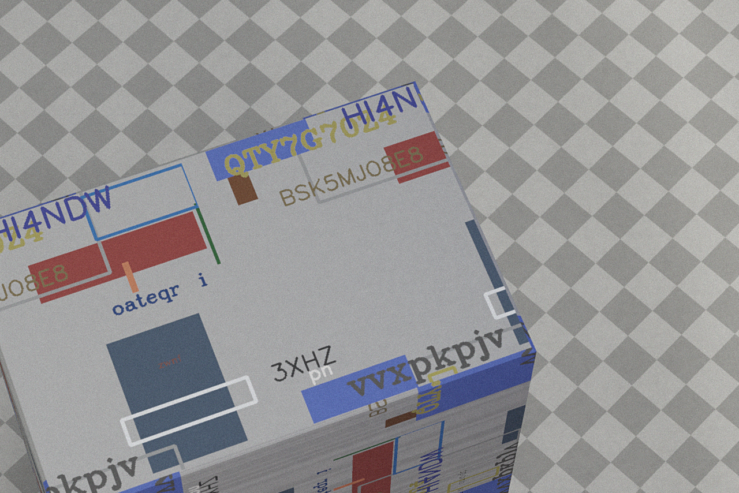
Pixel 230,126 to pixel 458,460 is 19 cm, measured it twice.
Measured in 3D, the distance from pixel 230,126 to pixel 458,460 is 19 cm.
